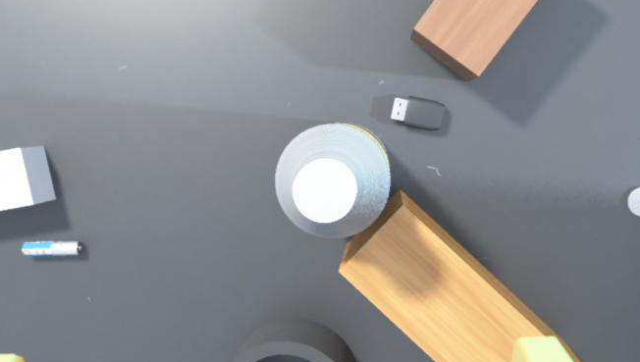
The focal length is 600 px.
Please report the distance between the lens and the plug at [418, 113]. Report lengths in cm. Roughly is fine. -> 40
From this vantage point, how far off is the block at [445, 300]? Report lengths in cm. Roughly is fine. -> 35
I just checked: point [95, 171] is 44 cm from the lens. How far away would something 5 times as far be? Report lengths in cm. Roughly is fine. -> 220
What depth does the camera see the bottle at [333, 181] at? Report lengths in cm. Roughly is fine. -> 28
